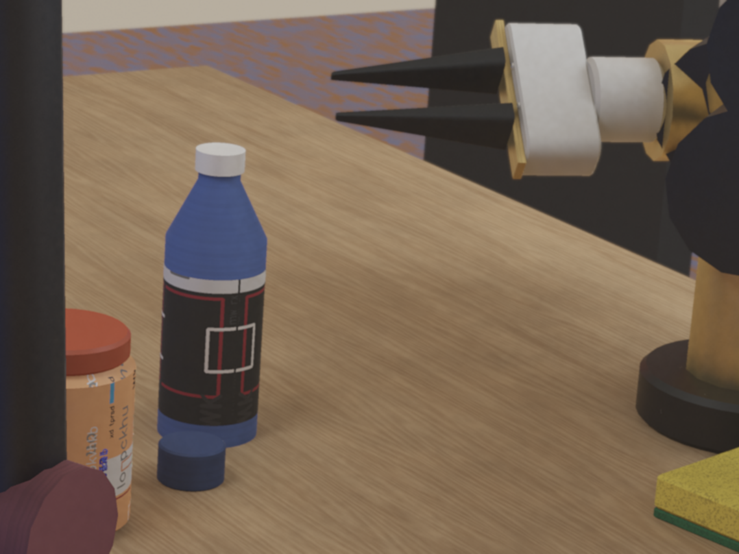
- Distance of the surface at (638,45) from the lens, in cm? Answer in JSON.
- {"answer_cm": 386.9}
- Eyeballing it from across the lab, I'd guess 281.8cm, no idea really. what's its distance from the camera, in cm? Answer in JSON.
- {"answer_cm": 386.9}
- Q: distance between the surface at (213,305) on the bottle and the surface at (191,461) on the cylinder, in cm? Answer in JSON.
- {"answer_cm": 10.2}
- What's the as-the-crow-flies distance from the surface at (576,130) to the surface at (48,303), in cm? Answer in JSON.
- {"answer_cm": 72.7}
